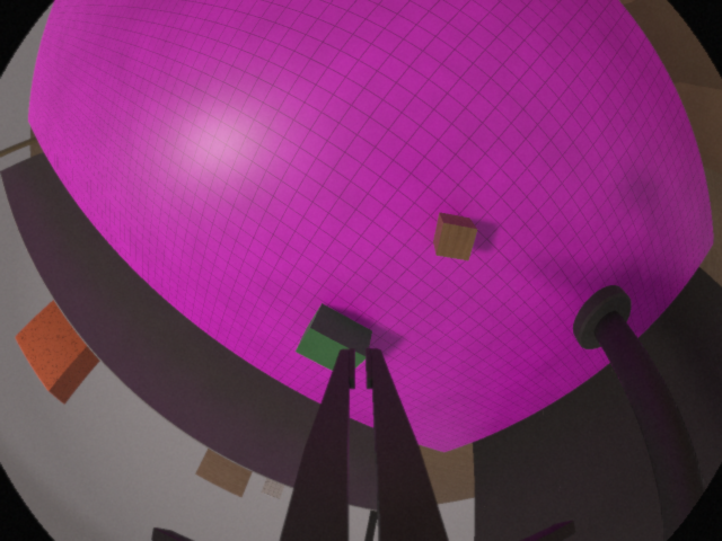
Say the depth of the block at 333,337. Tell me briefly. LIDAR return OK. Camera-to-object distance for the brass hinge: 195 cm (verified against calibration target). Around 25 cm.
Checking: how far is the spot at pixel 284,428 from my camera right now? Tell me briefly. Maybe 46 cm.
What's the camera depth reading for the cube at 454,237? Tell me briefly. About 18 cm.
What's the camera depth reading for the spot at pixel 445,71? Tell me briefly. 14 cm or so.
